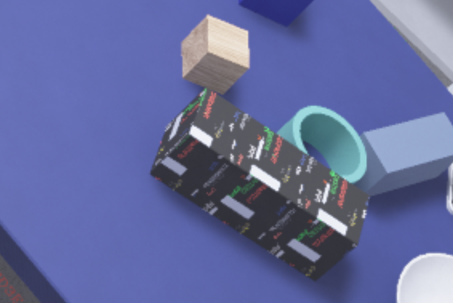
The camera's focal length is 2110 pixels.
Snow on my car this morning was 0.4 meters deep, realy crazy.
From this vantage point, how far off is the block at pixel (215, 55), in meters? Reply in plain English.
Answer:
Looks like 2.13 meters.
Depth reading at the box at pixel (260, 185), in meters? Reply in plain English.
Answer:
About 2.03 meters.
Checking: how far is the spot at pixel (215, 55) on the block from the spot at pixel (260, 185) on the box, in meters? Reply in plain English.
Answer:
Straight line: 0.17 meters.
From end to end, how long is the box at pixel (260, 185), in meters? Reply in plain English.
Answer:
Probably 0.22 meters.
